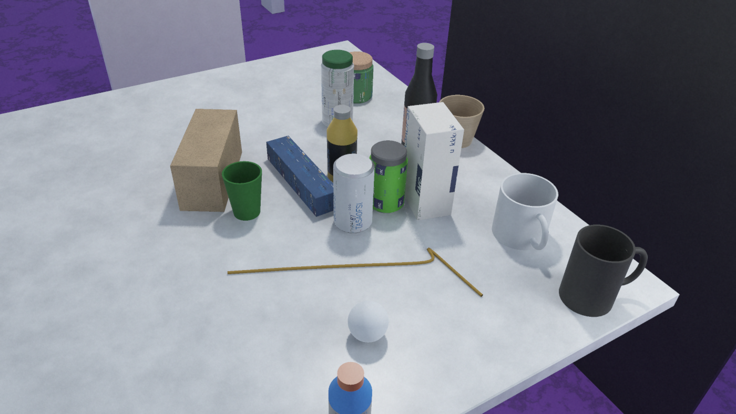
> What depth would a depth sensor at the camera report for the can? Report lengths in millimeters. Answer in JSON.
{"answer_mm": 954}
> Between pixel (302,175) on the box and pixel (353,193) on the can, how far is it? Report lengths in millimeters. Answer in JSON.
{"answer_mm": 151}
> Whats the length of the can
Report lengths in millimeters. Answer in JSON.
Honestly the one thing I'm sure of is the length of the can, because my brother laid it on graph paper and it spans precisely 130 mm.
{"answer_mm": 130}
